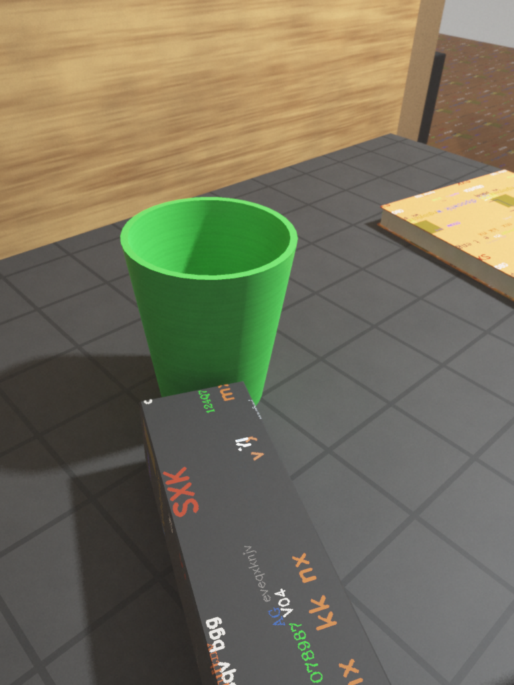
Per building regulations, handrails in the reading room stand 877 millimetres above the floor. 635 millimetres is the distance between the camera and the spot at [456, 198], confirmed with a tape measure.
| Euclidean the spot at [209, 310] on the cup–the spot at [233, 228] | 90 millimetres |
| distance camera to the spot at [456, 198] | 635 millimetres |
